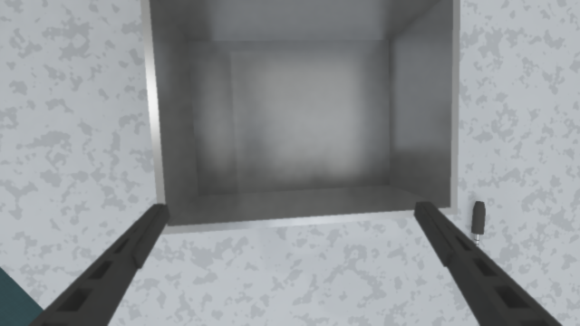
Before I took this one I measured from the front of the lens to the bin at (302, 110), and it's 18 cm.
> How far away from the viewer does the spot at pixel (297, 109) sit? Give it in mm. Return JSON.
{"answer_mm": 180}
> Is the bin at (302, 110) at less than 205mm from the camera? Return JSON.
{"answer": true}
